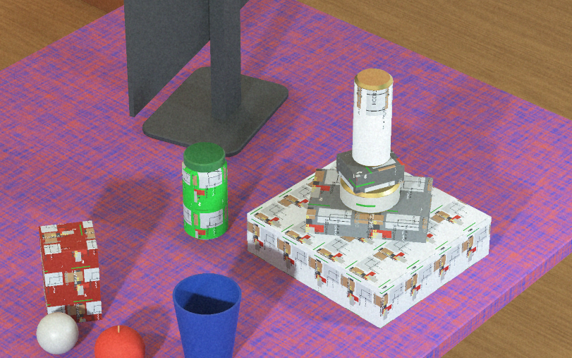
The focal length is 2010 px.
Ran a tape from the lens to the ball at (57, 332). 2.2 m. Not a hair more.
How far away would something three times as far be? 6.6 m
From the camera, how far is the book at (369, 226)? 2.3 m
